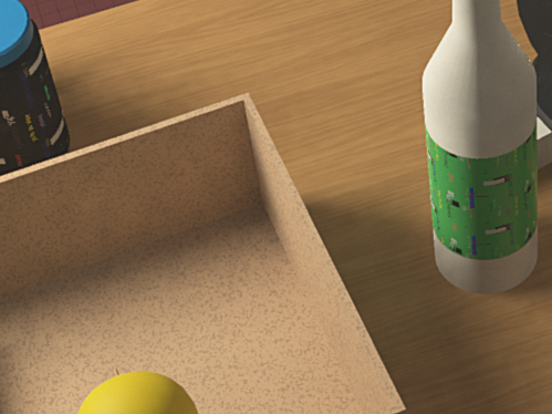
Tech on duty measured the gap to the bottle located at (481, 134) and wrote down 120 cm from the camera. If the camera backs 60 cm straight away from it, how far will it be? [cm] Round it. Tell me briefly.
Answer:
It works out to 180 cm.
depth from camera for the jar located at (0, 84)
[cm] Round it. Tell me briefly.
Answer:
The z-distance from the camera to the jar located at (0, 84) is 136 cm.
